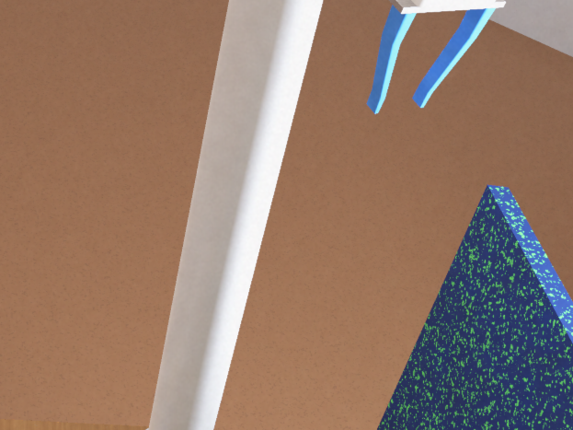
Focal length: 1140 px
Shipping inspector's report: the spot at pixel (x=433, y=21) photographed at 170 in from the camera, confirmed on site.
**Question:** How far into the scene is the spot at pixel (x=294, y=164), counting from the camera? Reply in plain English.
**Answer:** Measured from the camera, the spot at pixel (x=294, y=164) is 127.1 in away.

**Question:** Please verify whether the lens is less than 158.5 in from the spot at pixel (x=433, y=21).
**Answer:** No.

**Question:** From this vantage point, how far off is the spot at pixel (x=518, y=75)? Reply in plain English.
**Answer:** The camera is separated from the spot at pixel (x=518, y=75) by 162.8 in.

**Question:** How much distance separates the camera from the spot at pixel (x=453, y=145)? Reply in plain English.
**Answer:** The camera is separated from the spot at pixel (x=453, y=145) by 140.8 in.

